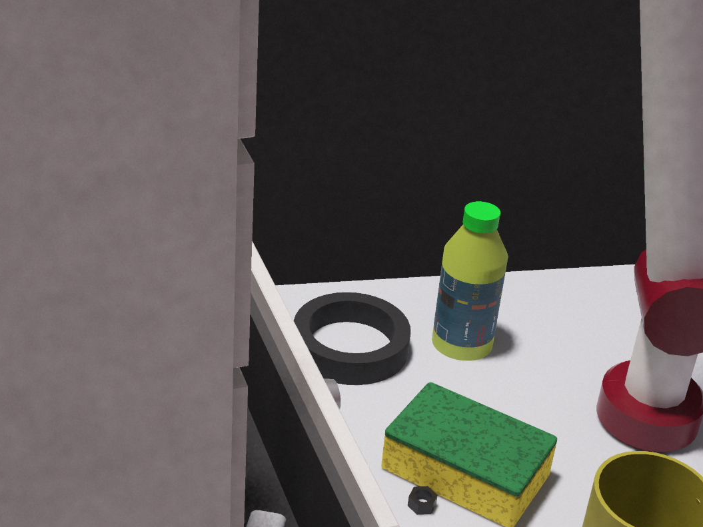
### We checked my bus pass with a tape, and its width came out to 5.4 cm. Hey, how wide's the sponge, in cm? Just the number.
8.1

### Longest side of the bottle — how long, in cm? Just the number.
14.5

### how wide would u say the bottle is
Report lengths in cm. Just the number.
5.4

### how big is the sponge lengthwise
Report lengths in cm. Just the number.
12

